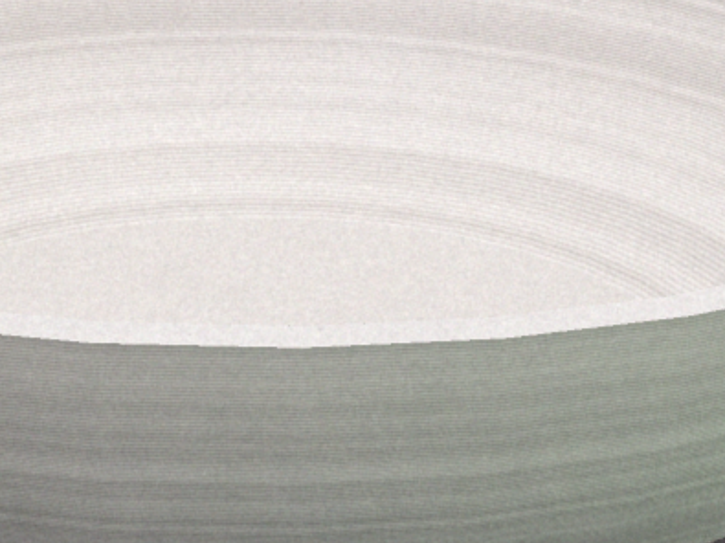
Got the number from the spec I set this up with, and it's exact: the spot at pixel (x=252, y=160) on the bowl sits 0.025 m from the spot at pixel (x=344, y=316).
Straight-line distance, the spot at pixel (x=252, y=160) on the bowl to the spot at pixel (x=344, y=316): 0.025 m.
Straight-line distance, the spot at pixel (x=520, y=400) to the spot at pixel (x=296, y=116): 0.096 m.
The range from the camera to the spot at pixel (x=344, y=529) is 0.167 m.
